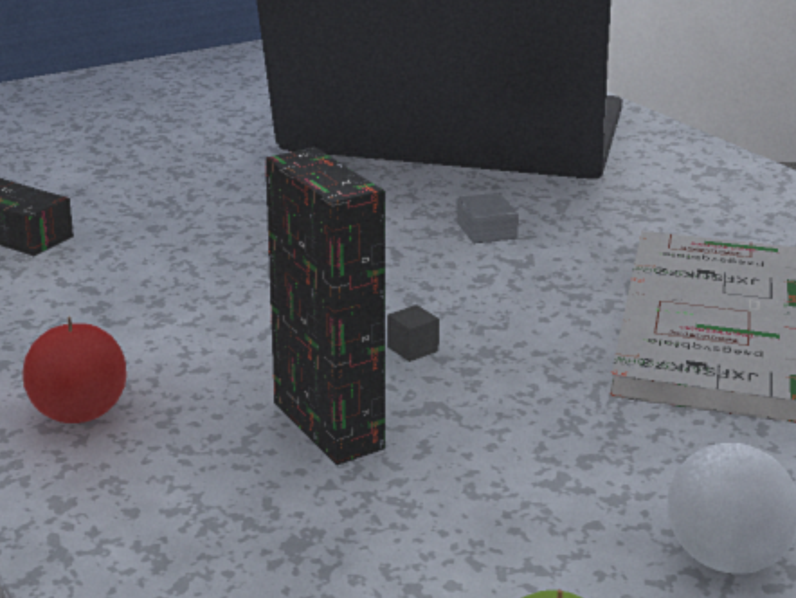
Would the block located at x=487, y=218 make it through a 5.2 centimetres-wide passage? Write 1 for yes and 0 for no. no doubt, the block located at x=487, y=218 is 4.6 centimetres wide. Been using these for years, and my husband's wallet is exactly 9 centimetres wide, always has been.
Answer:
1
